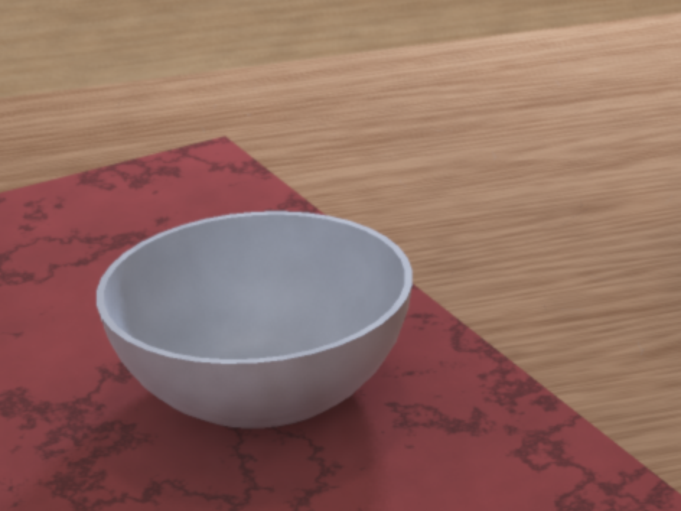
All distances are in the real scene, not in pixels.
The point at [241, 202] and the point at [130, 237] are 6.5cm apart.
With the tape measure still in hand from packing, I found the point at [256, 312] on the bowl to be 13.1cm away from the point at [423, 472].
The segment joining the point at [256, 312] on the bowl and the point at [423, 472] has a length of 13.1cm.
